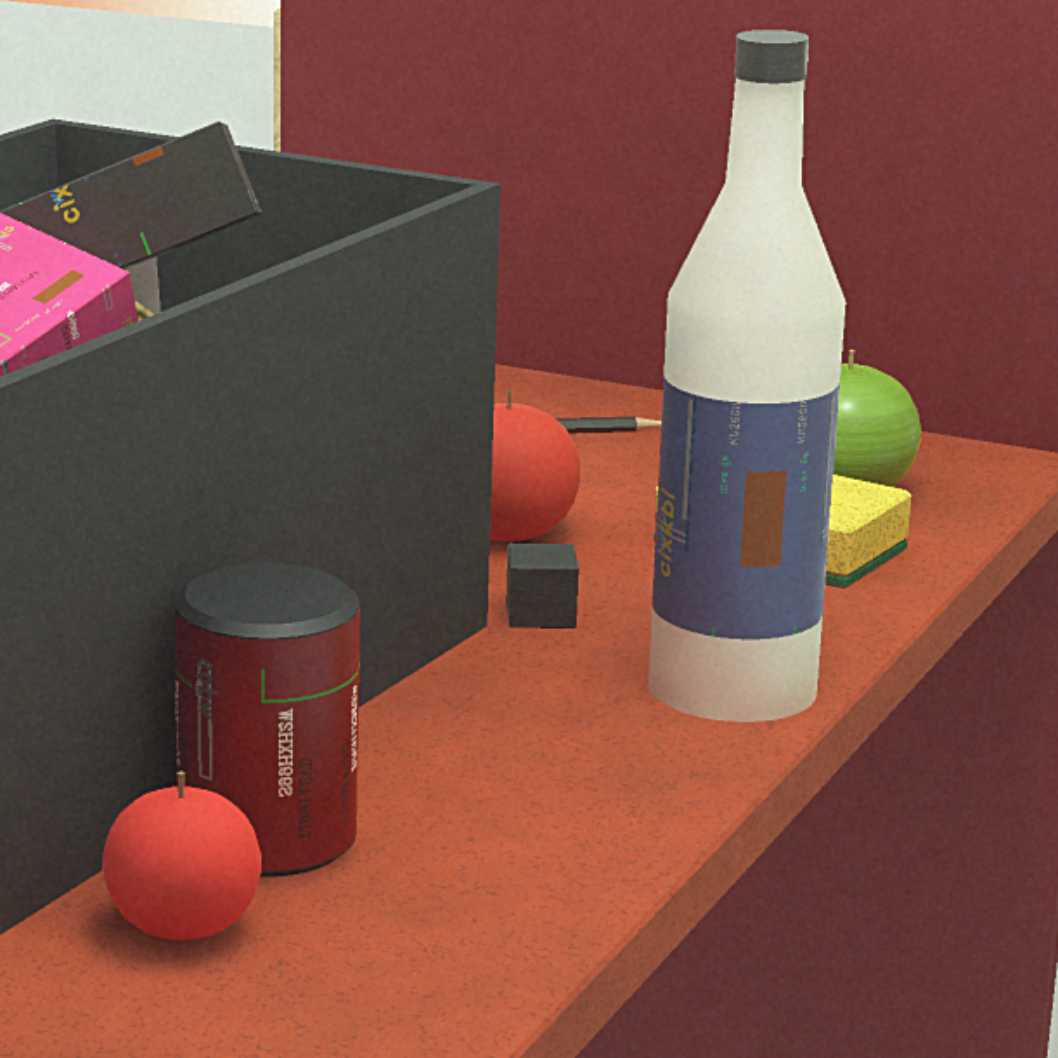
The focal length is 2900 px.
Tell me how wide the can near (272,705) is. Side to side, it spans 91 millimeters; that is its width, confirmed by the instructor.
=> 91 millimeters
